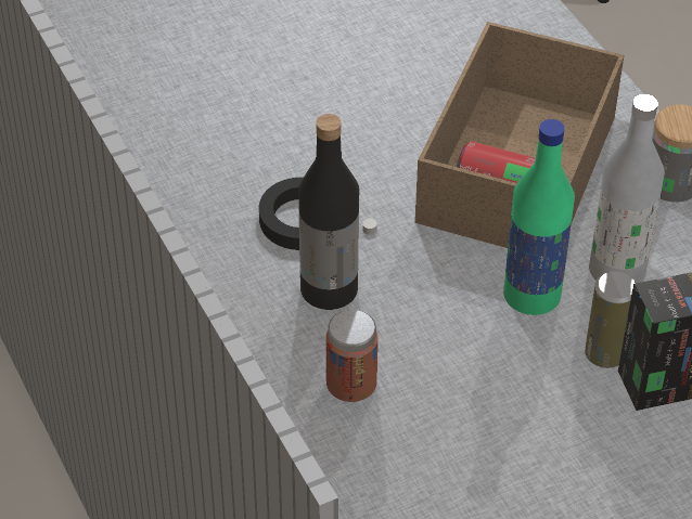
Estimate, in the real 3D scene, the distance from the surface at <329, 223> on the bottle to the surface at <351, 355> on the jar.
around 0.17m
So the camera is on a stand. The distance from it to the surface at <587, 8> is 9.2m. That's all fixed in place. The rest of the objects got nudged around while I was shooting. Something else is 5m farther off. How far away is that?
14.2m
